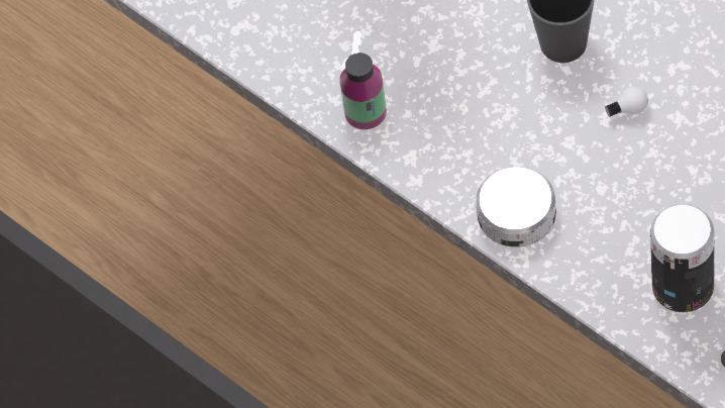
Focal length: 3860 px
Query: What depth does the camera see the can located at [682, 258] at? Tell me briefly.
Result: Along the camera's viewing axis, the can located at [682, 258] is 3.98 m out.
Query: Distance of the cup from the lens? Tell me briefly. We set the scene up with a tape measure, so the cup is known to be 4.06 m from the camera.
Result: The z-distance from the camera to the cup is 4.06 m.
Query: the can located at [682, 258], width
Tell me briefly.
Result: The can located at [682, 258] has a width of 0.06 m.
